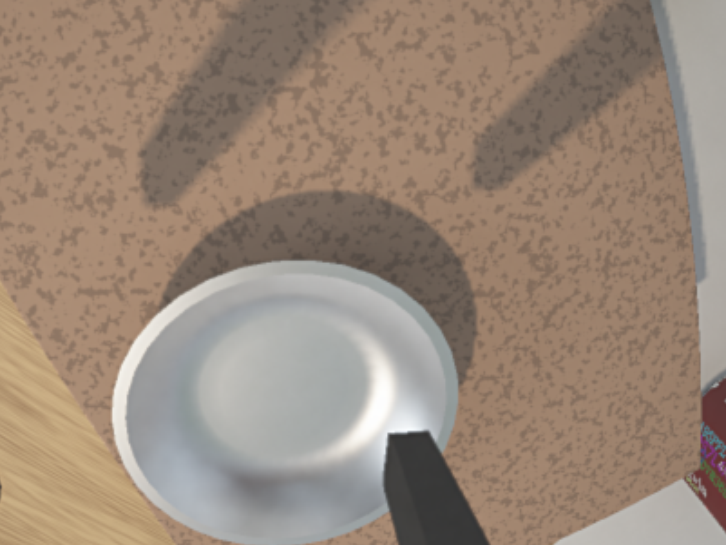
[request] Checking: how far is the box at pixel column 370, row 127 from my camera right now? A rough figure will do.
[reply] Roughly 15 cm
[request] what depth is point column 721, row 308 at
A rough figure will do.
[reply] Roughly 30 cm
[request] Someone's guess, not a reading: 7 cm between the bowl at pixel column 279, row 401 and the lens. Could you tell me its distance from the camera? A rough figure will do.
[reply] Roughly 16 cm
